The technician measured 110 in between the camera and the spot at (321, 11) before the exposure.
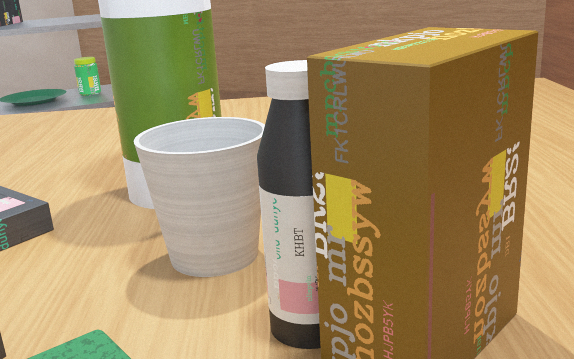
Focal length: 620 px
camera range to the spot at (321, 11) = 110 in
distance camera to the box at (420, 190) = 7.1 in
